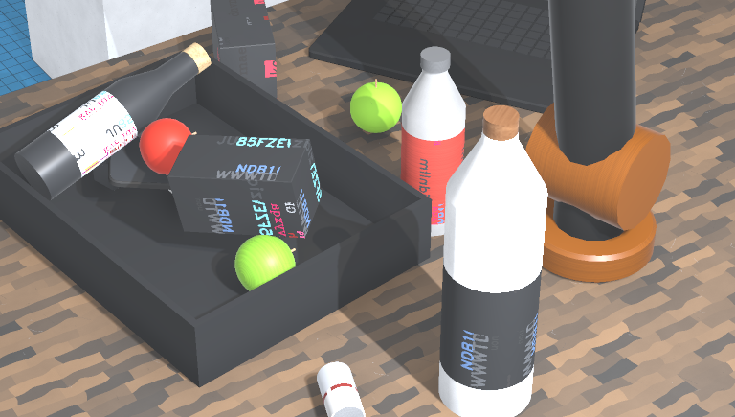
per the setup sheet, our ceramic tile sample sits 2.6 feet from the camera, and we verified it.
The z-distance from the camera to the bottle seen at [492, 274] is 4.8 feet.
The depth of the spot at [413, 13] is 7 feet.
